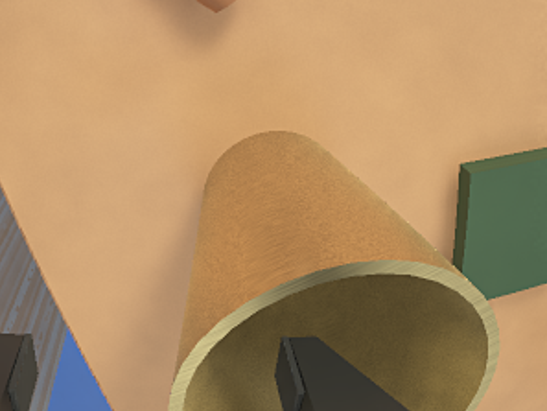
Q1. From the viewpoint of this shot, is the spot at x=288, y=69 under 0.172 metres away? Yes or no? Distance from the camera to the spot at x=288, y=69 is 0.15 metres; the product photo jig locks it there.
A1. yes

